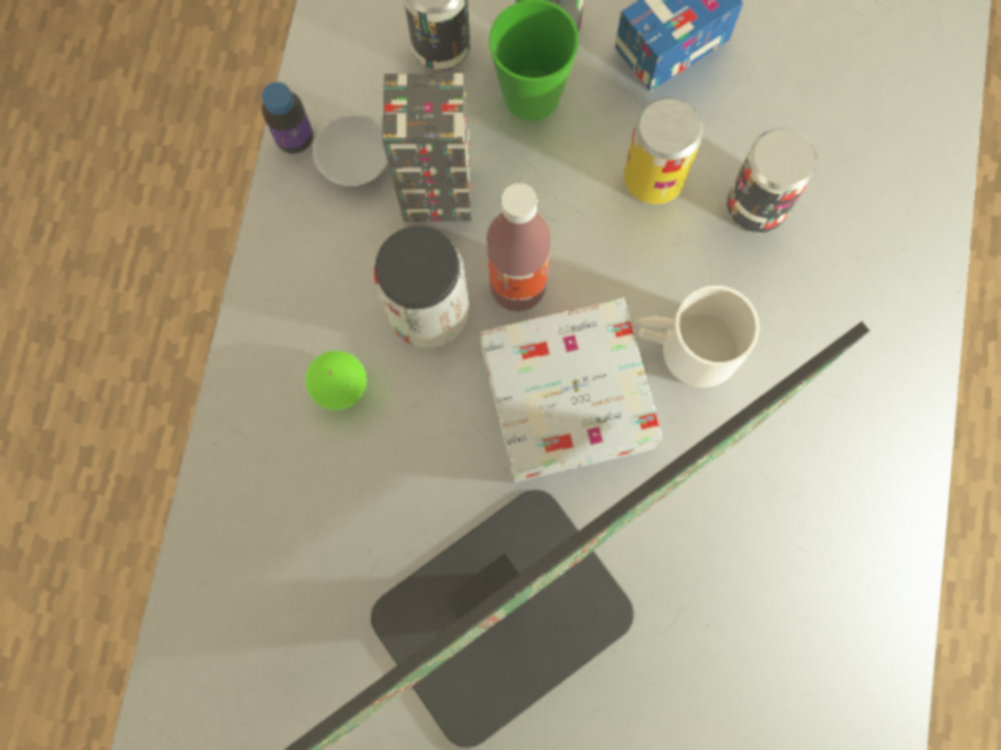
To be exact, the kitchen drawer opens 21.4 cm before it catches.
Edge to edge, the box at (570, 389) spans 14.7 cm.
